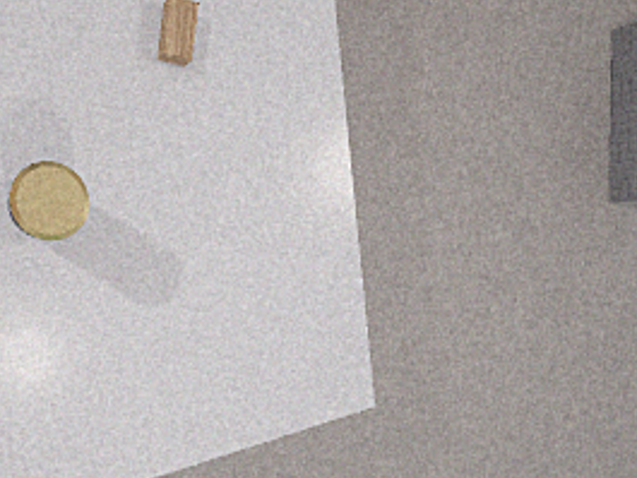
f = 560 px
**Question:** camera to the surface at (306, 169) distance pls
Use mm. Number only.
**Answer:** 612

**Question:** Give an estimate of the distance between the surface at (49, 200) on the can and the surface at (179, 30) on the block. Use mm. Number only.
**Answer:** 227

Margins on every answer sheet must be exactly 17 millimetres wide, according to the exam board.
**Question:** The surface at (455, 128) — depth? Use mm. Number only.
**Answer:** 1818

